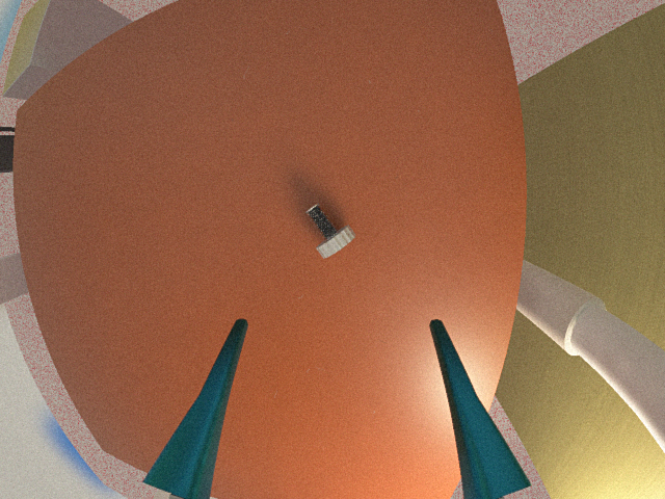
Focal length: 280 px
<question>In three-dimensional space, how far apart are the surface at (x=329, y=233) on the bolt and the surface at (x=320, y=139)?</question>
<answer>96 mm</answer>
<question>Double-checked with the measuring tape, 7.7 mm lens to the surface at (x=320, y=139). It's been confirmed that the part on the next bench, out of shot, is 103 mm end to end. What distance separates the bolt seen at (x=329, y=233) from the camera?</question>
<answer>257 mm</answer>
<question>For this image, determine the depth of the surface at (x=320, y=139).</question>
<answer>7.7 mm can't be right. It looks like about 264 mm.</answer>
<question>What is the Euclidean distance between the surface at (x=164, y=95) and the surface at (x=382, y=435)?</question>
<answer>545 mm</answer>
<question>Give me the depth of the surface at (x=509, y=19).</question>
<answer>873 mm</answer>
